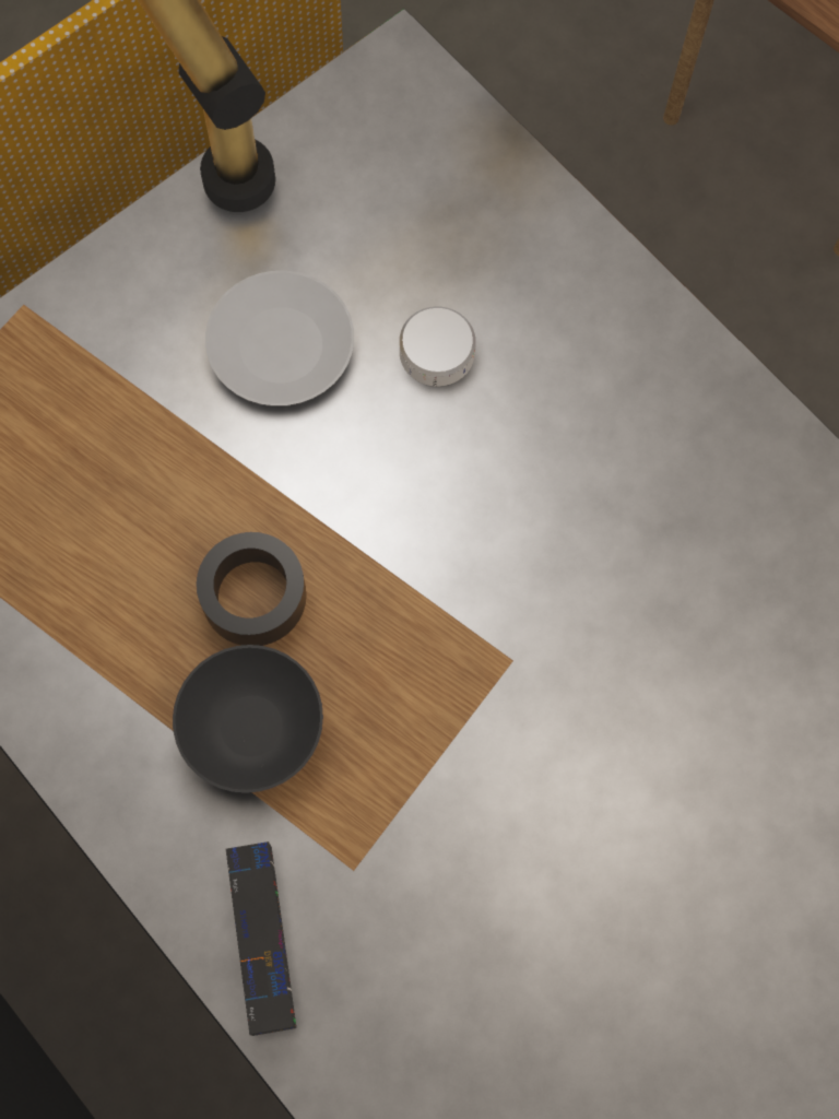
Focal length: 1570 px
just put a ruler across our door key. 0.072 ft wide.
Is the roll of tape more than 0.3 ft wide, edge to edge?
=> Yes
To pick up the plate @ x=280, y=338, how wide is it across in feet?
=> 0.5 ft
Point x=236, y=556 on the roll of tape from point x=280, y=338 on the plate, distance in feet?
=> 0.9 ft
